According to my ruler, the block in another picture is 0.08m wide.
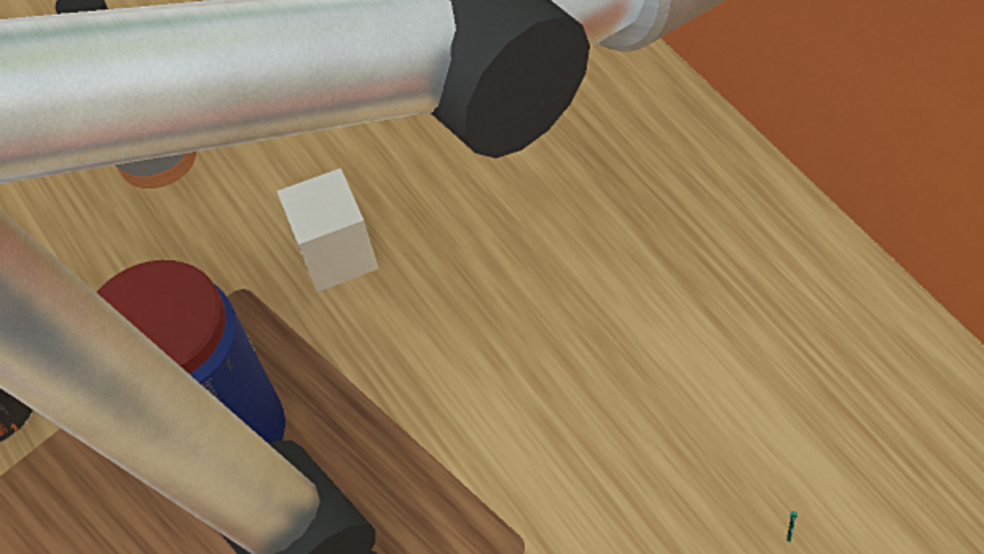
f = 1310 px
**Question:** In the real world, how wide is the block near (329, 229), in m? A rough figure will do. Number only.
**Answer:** 0.04

